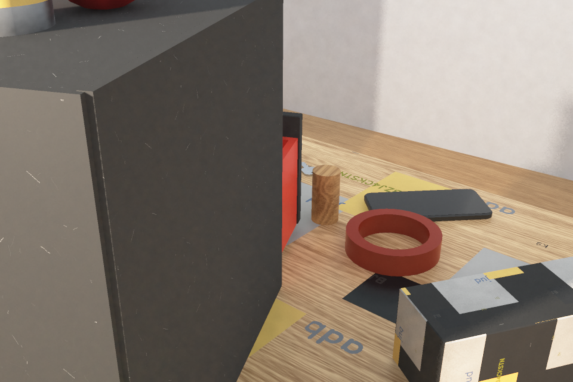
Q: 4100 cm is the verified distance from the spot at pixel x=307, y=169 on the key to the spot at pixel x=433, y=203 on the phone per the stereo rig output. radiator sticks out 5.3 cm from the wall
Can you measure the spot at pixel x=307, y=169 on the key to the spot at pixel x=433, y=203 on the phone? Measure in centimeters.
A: Roughly 18.7 cm. The 4100 cm figure must have the wrong number or unit.
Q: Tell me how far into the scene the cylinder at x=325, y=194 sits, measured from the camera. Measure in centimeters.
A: about 73.4 cm
